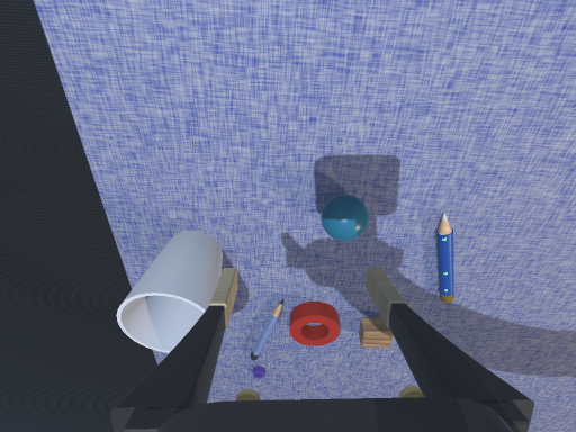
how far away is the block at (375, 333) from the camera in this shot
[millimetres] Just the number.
361

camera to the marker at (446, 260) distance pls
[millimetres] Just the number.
305

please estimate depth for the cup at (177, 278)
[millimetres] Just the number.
247

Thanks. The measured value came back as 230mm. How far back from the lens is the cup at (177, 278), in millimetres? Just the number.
230

